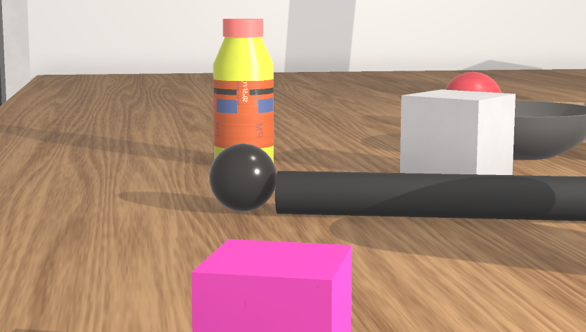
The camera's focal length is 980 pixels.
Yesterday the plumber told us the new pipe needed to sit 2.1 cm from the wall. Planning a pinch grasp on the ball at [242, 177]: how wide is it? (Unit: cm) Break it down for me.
Distance ≈ 56.8 cm
Edge pixels: (209, 177), (276, 177)
Apparent size = 276 − 209 = 67 px
Real size = distance × apparent size ÷ focal length = 56.8 × 67 ÷ 980 = 3.9 cm
